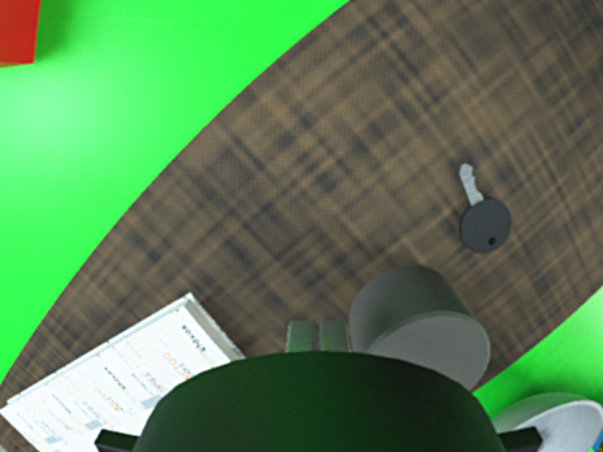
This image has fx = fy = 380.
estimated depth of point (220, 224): 159 millimeters.
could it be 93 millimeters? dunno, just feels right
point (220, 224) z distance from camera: 159 millimeters.
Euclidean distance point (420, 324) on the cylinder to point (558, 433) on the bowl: 194 millimeters.
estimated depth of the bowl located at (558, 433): 195 millimeters.
